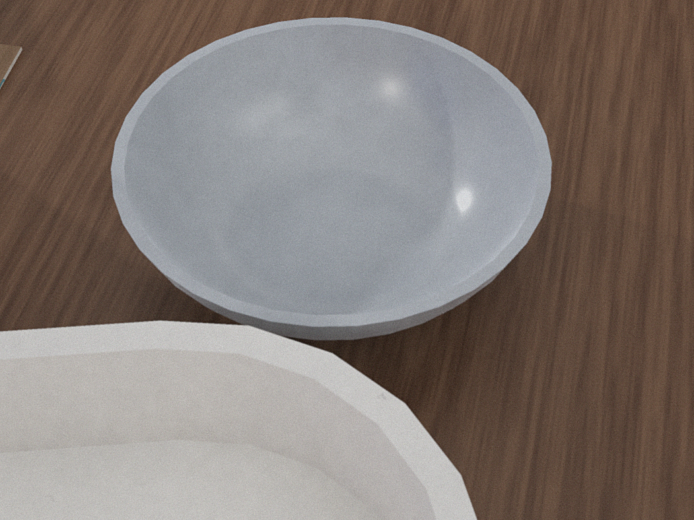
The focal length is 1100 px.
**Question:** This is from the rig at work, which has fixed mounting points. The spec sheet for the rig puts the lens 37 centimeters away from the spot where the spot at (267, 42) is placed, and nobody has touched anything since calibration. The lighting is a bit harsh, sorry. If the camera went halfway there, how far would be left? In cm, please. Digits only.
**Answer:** 18.5

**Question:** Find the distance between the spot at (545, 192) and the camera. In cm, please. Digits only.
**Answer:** 32

